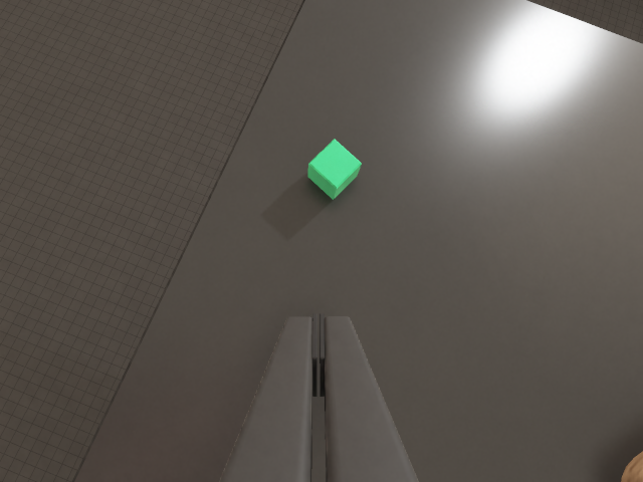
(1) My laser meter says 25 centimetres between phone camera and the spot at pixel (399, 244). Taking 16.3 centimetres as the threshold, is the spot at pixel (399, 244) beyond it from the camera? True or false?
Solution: True
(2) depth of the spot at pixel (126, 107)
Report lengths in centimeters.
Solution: Approximately 111.6 centimetres
